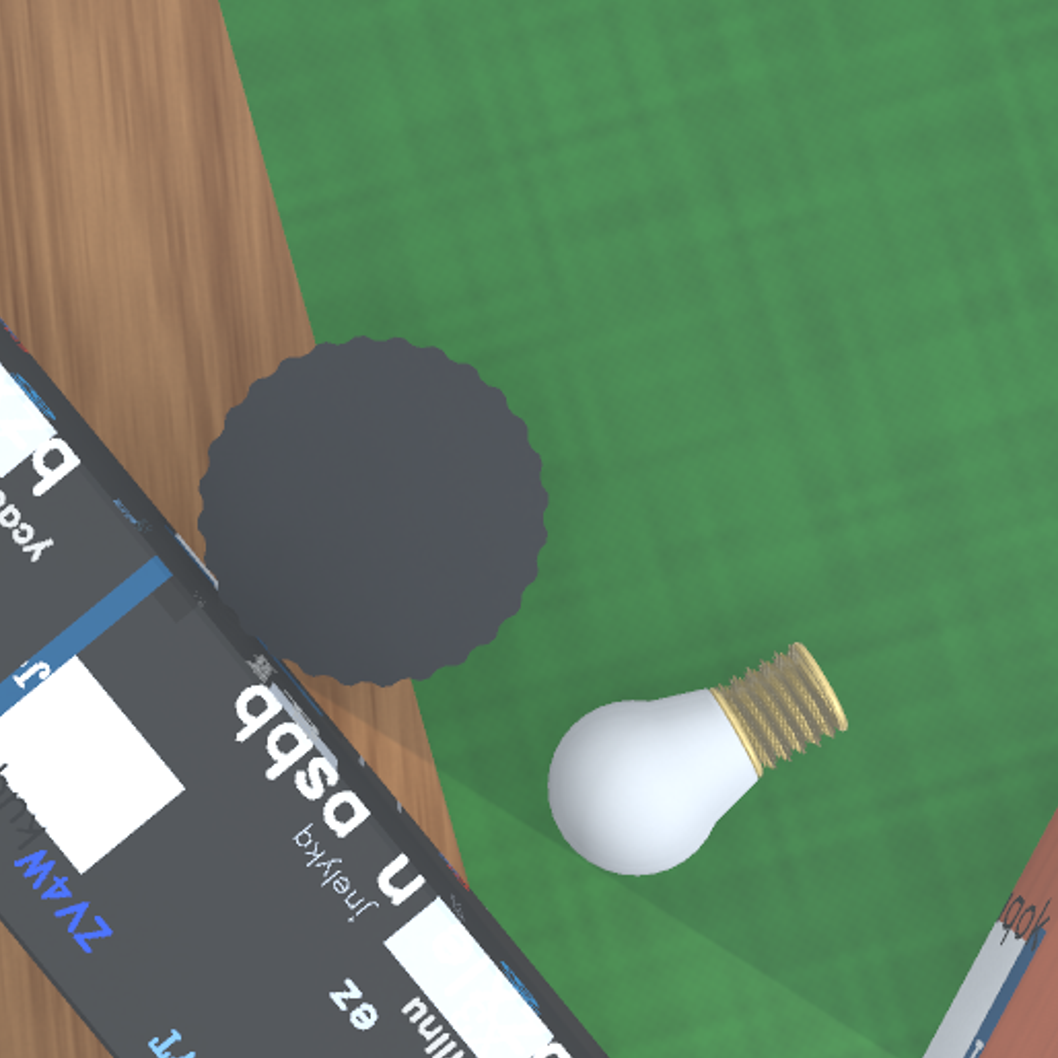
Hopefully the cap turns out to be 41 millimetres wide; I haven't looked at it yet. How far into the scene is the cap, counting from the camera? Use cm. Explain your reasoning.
Physical size ~ 4.5 cm
Endpoints: (202, 502), (543, 520)
Size in the image = sqrt((543 - 202)**2 + (520 - 502)**2) = 341 px
Focal length ~ 2250 px
Distance = focal length * physical size / size in the image = 2250 * 4.5 / 341 = 29.7 cm
